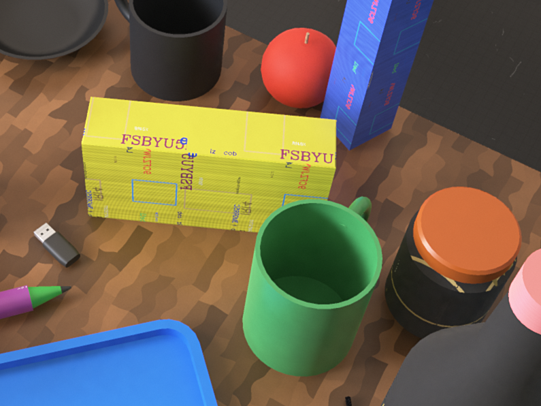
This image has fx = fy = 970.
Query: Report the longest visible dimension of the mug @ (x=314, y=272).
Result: My estimate is 12.3 centimeters.
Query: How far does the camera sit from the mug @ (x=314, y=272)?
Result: 69.5 centimeters or so.
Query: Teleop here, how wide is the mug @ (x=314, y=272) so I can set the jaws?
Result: About 7.6 centimeters.
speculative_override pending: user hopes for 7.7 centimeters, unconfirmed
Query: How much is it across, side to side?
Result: roughly 7.6 centimeters
